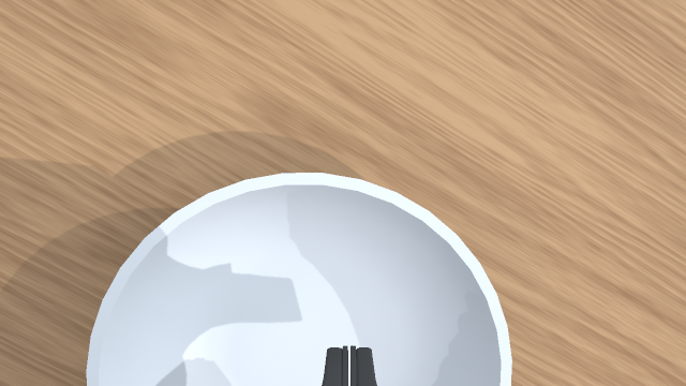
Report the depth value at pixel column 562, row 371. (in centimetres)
Roughly 16 centimeters
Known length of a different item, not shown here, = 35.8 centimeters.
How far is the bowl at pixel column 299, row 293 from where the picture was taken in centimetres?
Roughly 14.8 centimeters
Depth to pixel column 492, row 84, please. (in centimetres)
Roughly 14.8 centimeters
